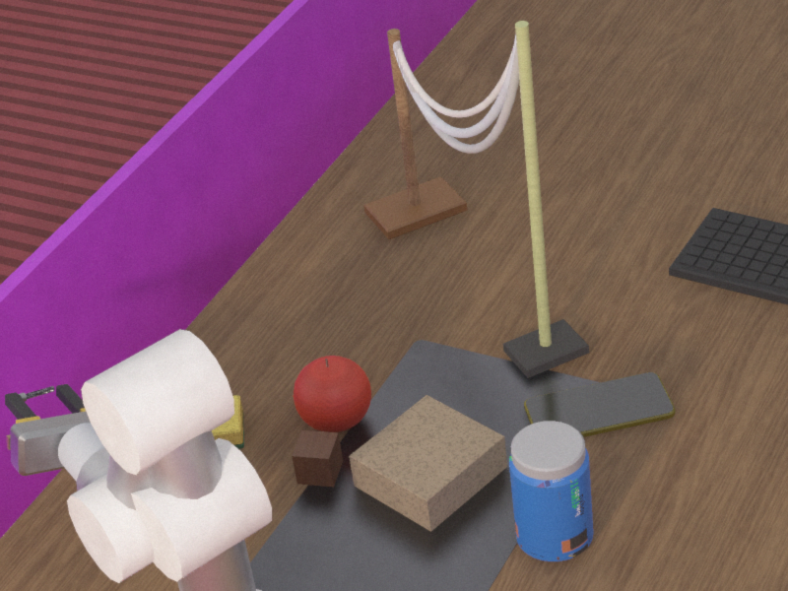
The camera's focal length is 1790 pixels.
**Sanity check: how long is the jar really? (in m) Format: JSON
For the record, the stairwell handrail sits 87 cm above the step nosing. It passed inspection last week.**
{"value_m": 0.14}

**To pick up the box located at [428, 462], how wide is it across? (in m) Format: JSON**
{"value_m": 0.13}

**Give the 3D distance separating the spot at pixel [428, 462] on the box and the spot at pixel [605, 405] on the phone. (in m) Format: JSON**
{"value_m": 0.22}

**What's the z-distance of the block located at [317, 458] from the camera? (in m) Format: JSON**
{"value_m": 1.84}

